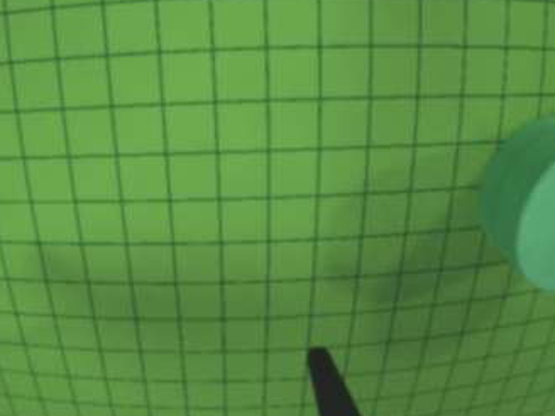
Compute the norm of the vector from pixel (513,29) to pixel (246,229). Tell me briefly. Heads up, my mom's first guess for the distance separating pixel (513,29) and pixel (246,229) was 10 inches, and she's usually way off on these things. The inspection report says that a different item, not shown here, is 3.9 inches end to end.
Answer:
I'd say 4 inches.
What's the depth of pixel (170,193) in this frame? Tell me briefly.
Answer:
It's about 5.9 inches away.
